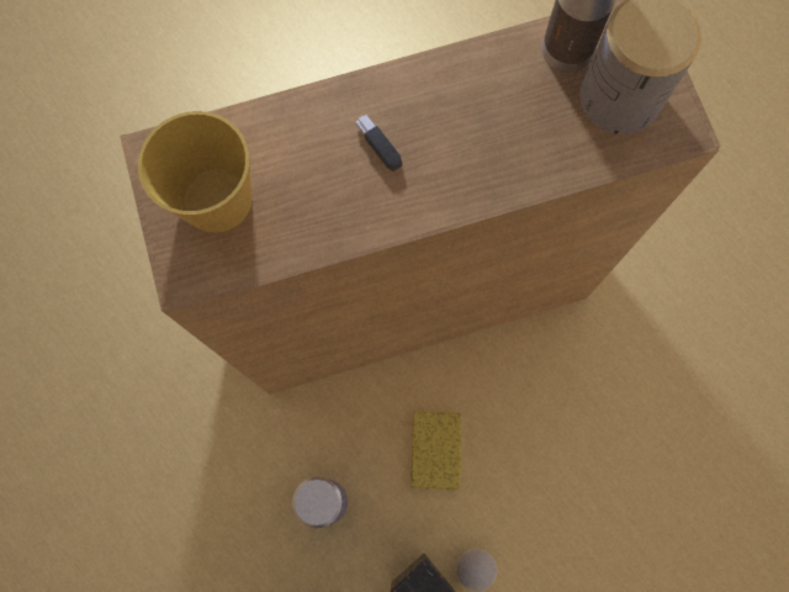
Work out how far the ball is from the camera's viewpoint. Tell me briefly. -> Roughly 109.3 cm from the viewpoint.
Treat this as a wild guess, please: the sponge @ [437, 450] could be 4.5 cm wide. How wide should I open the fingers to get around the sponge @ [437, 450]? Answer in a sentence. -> My estimate is 7 cm.
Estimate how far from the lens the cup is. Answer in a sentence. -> The camera is 71.1 cm from the cup.
